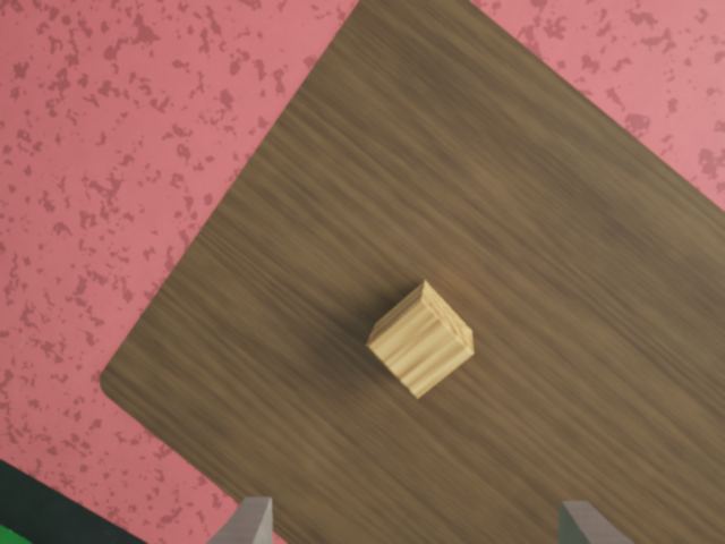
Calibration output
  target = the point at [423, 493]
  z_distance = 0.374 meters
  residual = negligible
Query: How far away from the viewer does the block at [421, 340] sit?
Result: ~0.304 meters
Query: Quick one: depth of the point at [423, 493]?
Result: 0.374 meters
